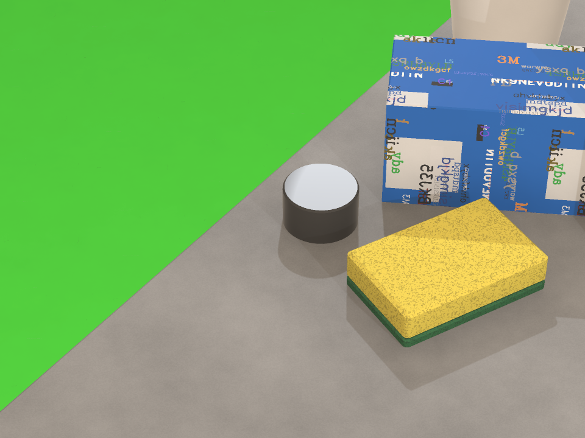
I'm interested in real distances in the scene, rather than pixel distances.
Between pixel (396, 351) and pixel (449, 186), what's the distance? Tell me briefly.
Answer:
Looks like 4.8 inches.
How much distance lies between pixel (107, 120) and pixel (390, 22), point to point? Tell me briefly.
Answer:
Around 19.9 inches.
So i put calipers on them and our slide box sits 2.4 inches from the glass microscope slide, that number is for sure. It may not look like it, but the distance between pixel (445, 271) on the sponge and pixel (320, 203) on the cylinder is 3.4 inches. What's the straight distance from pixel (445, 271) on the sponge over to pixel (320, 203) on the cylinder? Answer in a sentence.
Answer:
I get 3.4 inches.
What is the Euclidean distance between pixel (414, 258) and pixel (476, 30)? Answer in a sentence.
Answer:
I get 7.5 inches.
